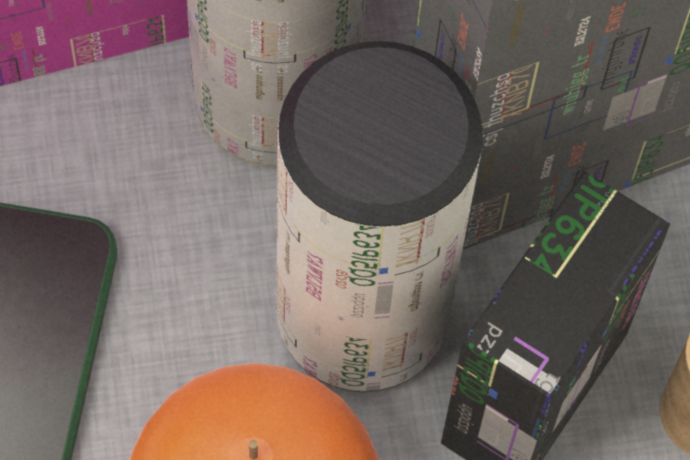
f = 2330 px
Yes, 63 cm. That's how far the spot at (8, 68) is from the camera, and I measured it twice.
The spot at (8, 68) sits 63 cm from the camera.
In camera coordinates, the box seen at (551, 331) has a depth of 53 cm.
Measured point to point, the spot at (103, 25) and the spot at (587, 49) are 15 cm apart.
